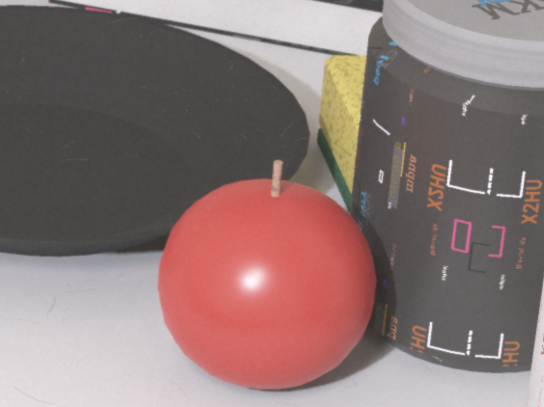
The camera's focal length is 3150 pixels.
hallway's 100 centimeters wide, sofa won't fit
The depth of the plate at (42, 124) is 101.5 centimeters.
